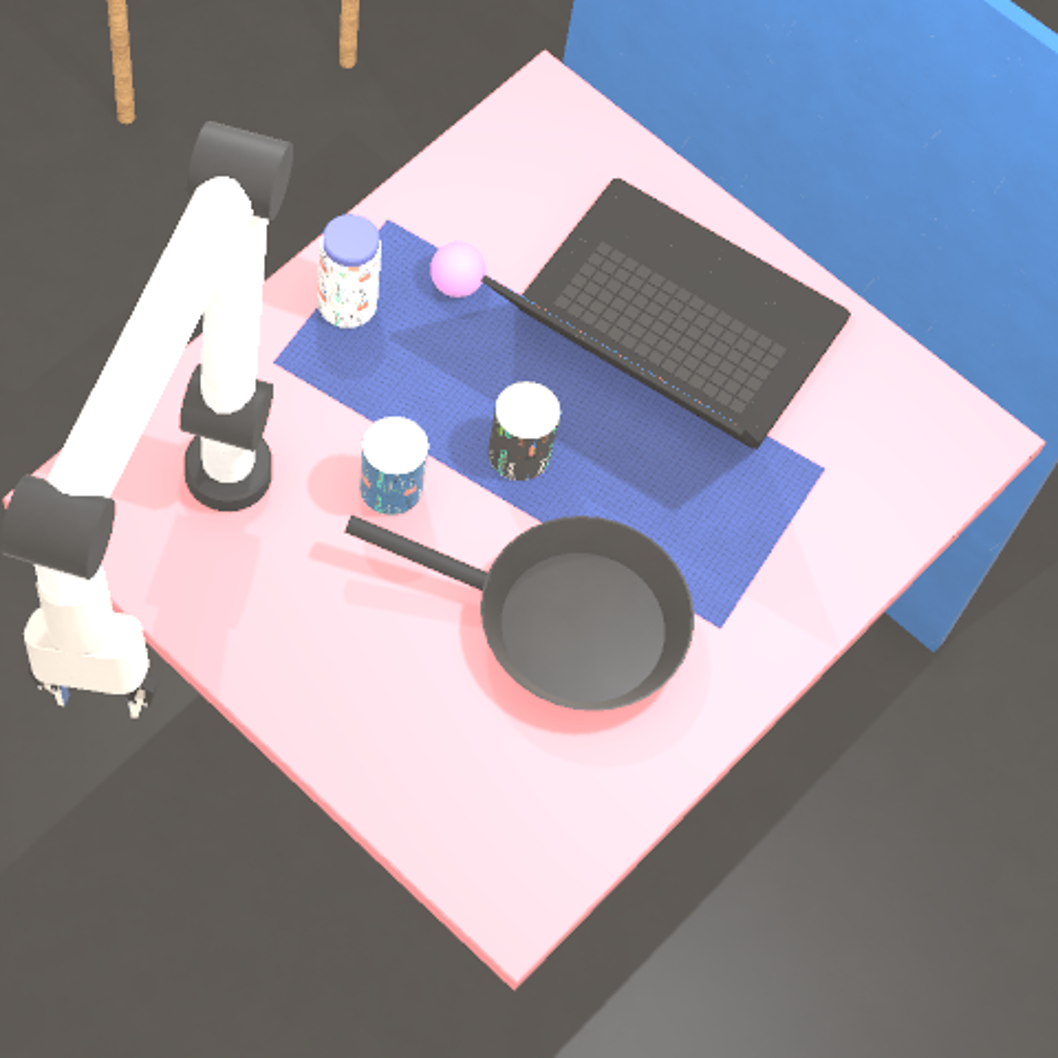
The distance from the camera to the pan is 2.68m.
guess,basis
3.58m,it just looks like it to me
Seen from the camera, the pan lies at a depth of 2.68m.
